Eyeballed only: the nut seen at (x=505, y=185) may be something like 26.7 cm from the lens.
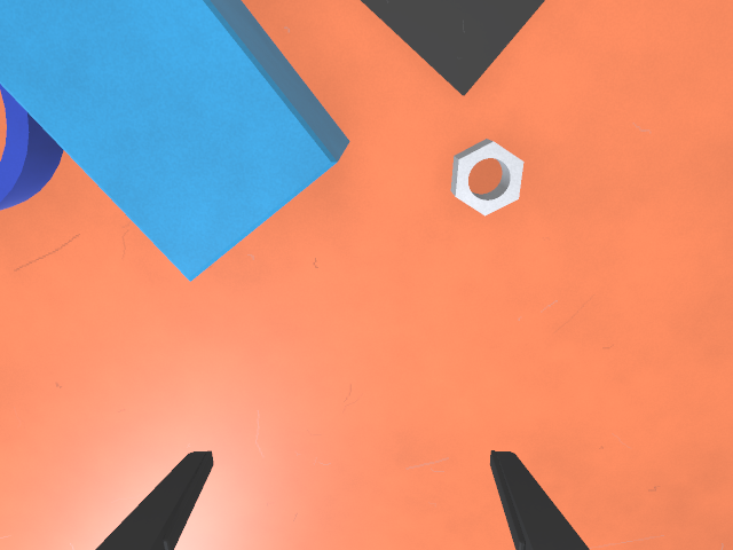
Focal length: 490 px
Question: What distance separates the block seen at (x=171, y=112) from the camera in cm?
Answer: 13.4

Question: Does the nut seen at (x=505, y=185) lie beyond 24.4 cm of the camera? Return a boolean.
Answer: False

